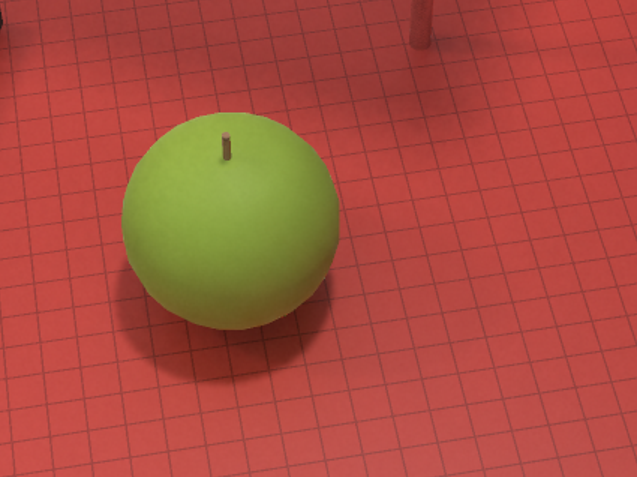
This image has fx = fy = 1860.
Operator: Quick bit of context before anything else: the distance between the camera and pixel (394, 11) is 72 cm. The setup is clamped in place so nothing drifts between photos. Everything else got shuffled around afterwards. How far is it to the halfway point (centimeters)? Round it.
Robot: 36
